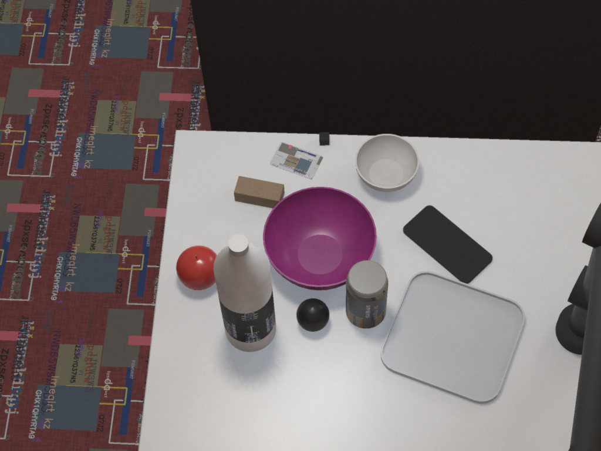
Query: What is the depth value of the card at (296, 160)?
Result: 2.31 m
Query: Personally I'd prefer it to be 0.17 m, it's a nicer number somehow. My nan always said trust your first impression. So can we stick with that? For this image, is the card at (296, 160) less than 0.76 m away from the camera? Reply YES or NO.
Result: NO
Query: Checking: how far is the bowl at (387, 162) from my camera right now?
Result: 2.3 m
